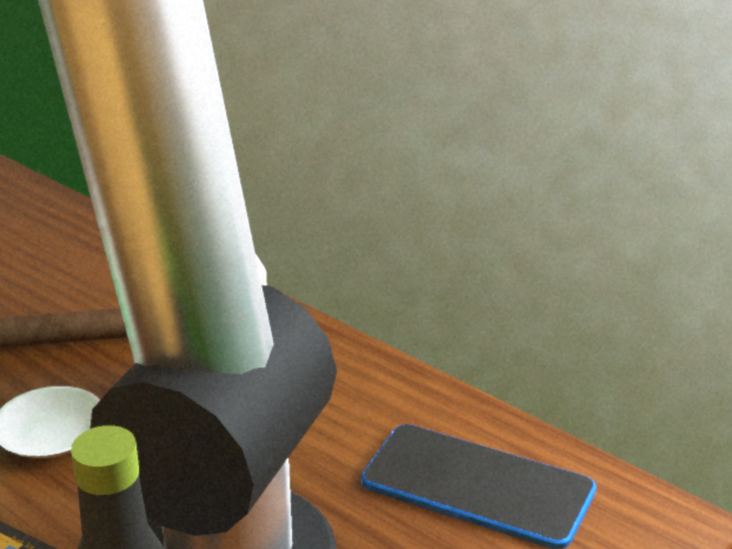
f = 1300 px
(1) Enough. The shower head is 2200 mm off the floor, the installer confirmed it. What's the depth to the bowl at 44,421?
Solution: 991 mm.
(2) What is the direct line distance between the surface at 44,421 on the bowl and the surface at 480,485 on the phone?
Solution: 336 mm.
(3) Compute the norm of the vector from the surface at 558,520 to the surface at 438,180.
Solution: 590 mm.
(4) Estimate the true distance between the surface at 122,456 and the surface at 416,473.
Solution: 367 mm.
